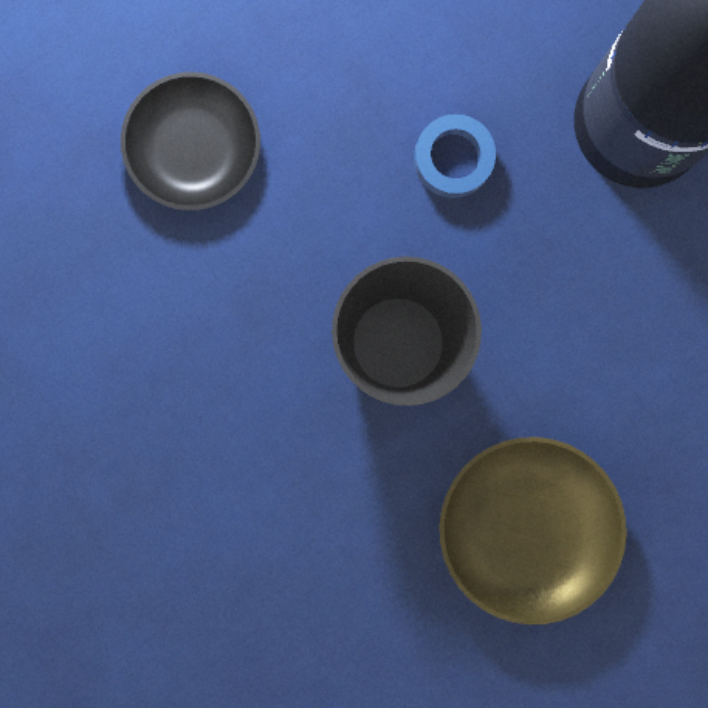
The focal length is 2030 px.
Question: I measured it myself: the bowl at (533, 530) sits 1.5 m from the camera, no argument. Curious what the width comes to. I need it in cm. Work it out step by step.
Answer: Depth = 150.0 cm (from the question)
Edges: (440, 530), (625, 530)
Size in pixels = 625 - 440 = 185 px
Physical size = depth * size in pixels / focal length = 150.0 * 185 / 2030 = 13.7 cm
